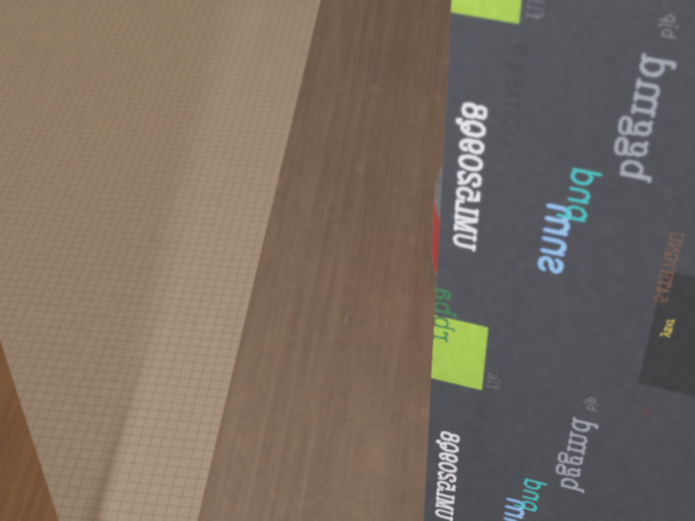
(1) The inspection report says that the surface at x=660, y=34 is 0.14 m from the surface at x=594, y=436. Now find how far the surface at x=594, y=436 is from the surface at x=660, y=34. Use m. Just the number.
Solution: 0.14
